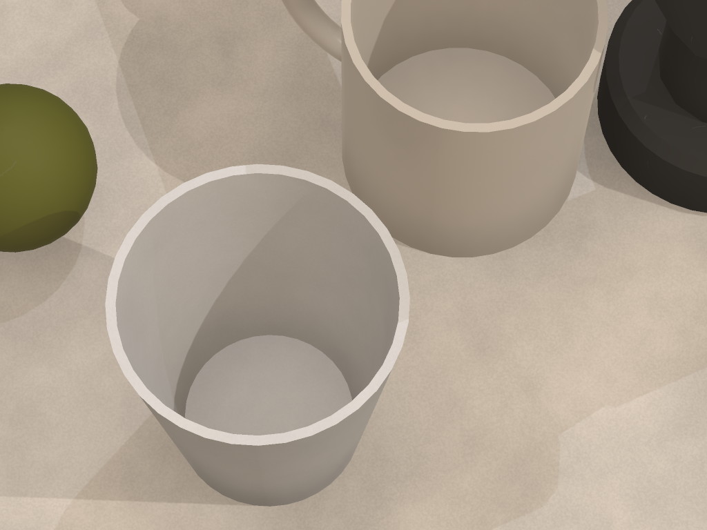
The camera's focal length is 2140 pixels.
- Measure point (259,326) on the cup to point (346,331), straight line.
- Looks like 37 millimeters.
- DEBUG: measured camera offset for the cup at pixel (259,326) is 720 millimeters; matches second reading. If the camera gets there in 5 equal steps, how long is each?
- It works out to 144 millimeters.
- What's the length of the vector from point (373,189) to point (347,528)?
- I get 114 millimeters.
